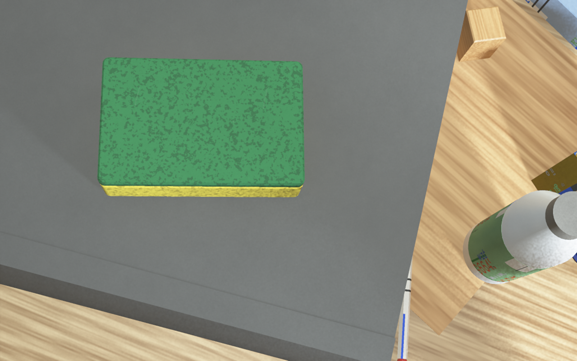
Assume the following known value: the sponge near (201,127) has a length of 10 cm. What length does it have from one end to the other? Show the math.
Real size ≈ 10.0 cm, as given
So the length is 10.0 cm.
